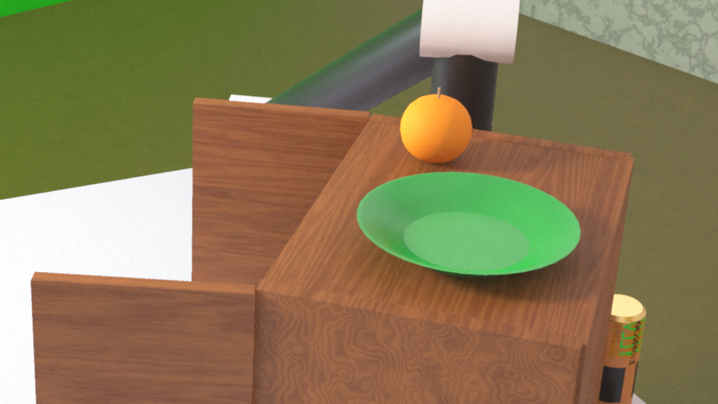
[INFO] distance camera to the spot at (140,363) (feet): 4
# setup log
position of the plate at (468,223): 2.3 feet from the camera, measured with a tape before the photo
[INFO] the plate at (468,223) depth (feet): 2.3
